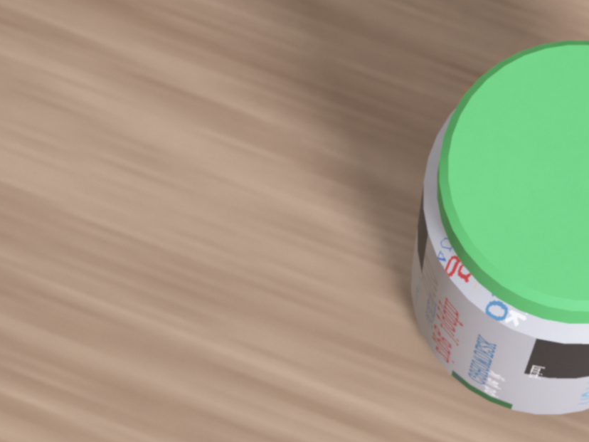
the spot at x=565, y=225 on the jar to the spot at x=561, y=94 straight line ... 32 mm
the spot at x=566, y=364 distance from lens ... 565 mm
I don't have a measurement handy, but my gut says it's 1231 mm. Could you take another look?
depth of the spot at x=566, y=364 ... 565 mm
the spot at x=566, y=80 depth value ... 545 mm
